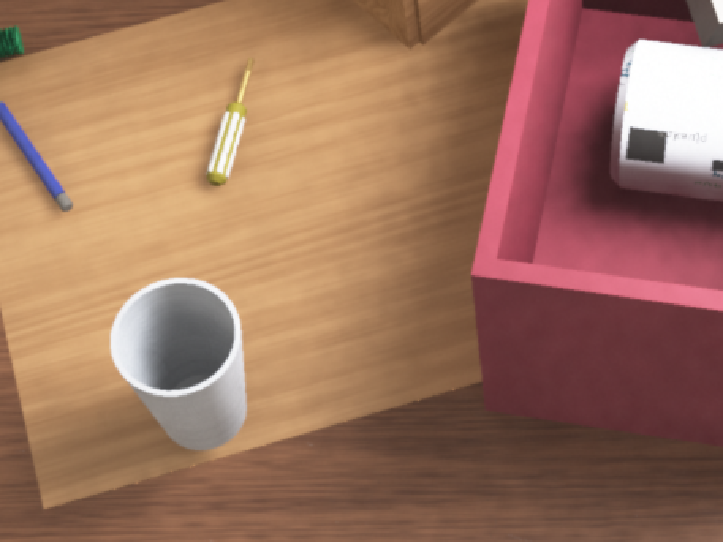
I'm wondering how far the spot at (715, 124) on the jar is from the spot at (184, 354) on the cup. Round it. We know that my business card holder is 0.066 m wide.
About 0.3 m.

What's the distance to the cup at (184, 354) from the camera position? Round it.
About 1.3 m.

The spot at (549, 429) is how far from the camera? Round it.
About 1.2 m.

